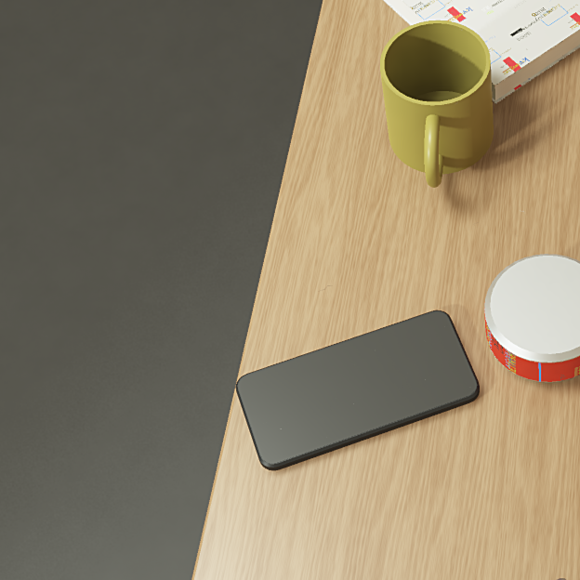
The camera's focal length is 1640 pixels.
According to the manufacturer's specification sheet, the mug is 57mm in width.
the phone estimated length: 114mm
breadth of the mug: 57mm
